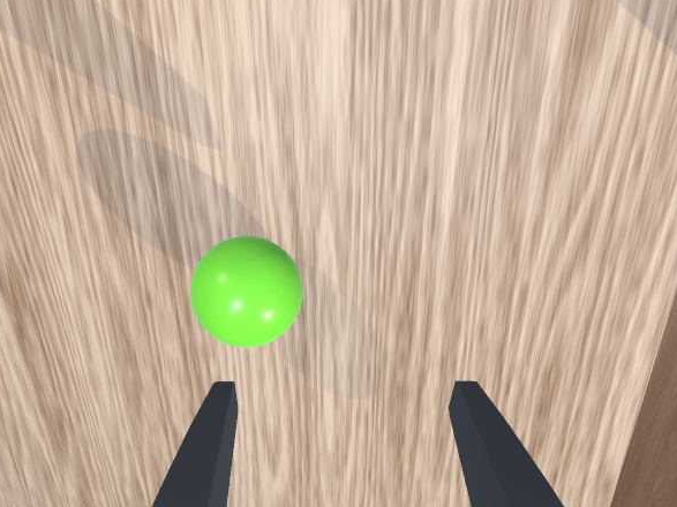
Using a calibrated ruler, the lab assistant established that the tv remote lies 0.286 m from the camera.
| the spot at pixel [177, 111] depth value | 0.184 m |
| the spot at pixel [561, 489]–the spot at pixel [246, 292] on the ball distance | 0.169 m |
